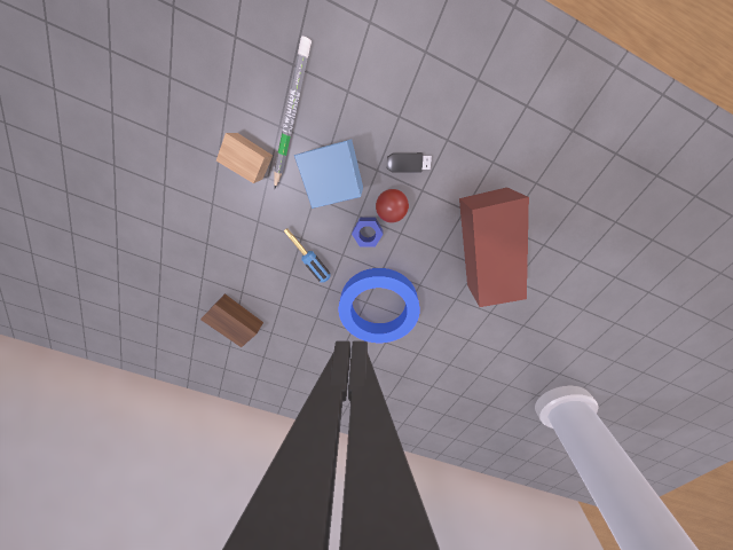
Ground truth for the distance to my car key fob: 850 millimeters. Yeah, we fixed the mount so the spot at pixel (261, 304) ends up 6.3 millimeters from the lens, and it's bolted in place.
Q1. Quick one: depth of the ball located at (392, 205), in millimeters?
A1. approx. 285 millimeters

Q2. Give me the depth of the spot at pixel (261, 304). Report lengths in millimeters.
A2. Roughly 396 millimeters. The 6.3 millimeters figure must have the wrong number or unit.

